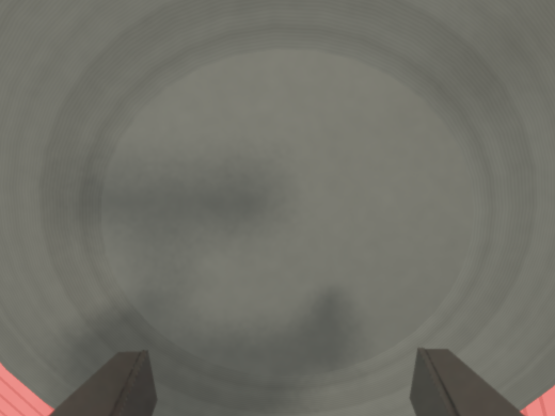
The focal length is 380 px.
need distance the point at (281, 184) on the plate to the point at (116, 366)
Approximately 3.3 inches.
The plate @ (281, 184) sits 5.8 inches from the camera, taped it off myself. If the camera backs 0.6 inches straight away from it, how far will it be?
It works out to 6.4 inches.
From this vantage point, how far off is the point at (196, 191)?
5.9 inches.
